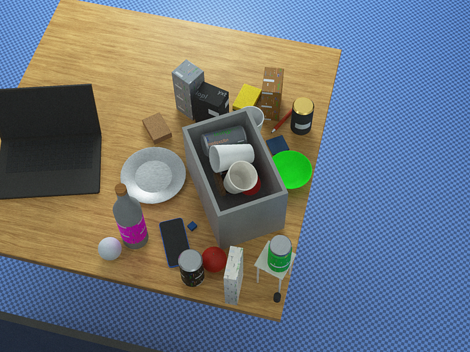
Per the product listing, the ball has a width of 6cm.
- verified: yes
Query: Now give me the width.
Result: It's 6cm, as stated.
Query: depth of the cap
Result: It's 183cm away.
